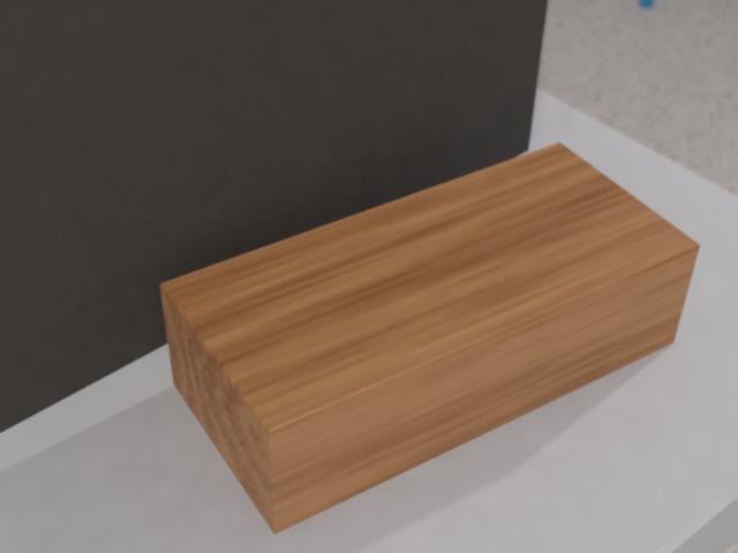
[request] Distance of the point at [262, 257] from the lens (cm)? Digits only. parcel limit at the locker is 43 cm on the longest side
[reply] 26.6
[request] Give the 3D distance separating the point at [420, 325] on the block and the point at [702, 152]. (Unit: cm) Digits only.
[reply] 169.9
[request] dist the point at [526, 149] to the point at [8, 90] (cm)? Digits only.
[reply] 19.3
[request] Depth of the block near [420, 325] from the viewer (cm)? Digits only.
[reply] 24.8
